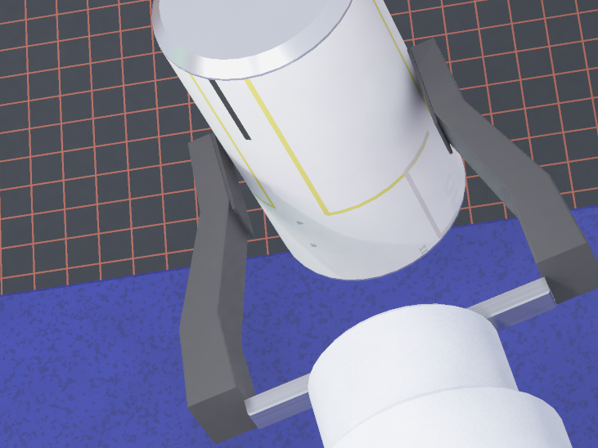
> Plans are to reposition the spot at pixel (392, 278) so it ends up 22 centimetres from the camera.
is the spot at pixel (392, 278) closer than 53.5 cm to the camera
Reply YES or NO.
NO
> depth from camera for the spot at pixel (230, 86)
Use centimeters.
67.6
